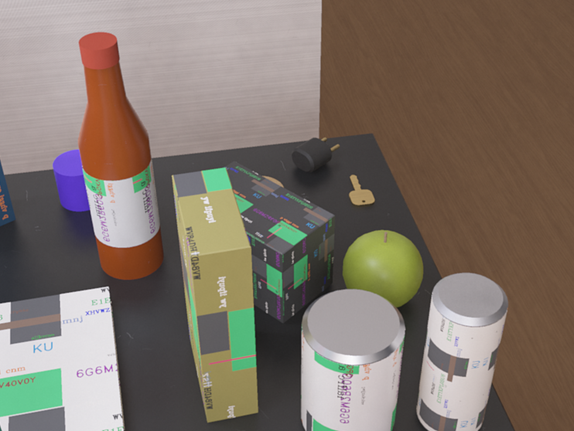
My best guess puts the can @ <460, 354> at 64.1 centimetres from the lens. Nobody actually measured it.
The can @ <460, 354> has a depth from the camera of 61.4 centimetres.
